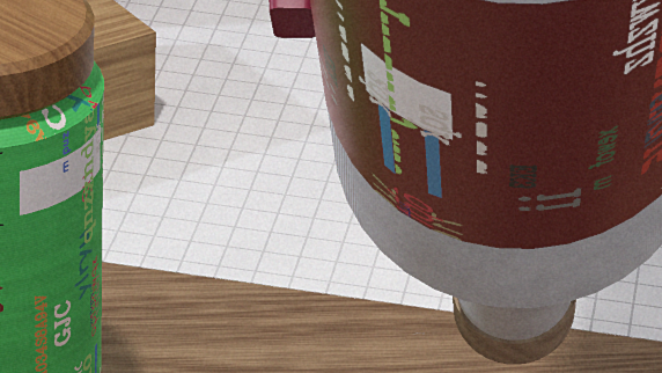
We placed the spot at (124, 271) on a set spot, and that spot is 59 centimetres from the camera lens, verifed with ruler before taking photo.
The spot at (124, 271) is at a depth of 59 centimetres.
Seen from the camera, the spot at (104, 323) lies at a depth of 57 centimetres.
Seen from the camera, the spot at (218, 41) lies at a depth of 68 centimetres.
